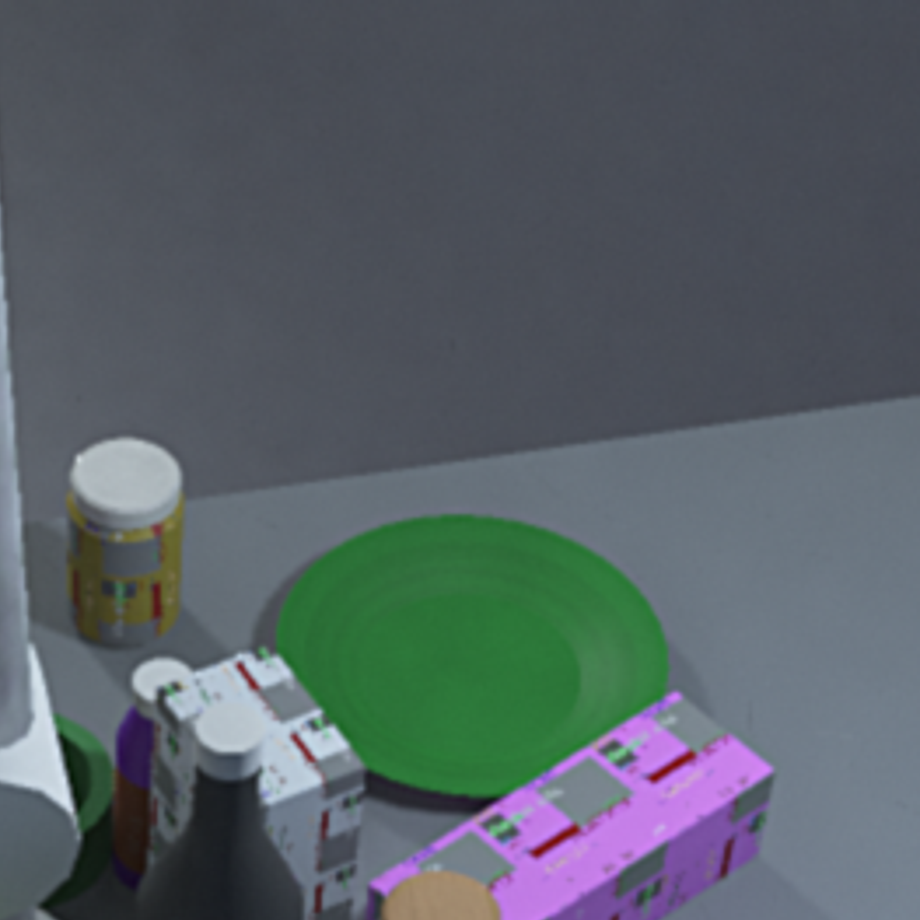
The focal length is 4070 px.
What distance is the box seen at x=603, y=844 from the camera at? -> 2.03 m
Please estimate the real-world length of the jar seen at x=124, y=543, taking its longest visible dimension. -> 0.11 m
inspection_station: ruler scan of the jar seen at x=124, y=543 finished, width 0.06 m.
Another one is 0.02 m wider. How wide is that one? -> 0.08 m
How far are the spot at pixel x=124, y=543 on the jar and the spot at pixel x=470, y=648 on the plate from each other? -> 0.21 m
